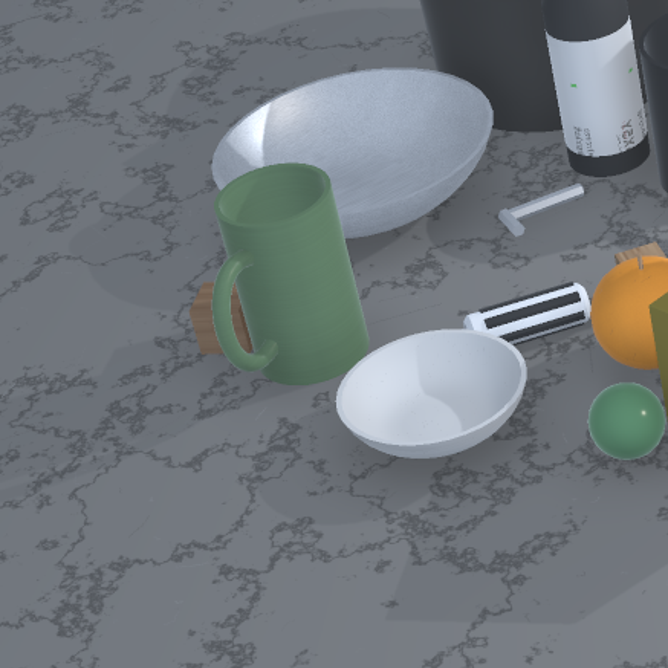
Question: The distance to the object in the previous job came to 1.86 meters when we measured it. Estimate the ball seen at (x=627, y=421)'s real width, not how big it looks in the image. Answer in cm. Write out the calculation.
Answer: Distance ≈ 123.7 cm
Endpoints: (592, 404), (660, 438)
Apparent size = √((660 - 592)² + (438 - 404)²) = 76 px
Focal length ≈ 2430 px
True size = distance × apparent size / focal length = 123.7 × 76 / 2430 = 3.9 cm
